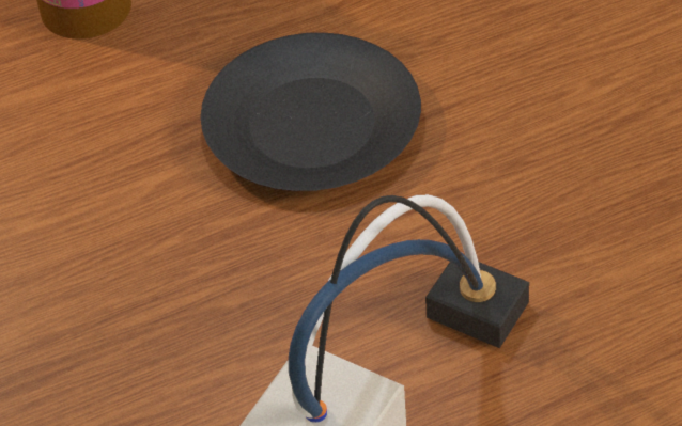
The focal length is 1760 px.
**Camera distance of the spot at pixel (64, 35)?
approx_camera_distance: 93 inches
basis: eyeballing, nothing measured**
Relative to the camera, the spot at pixel (64, 35) sits at a depth of 66.2 inches.

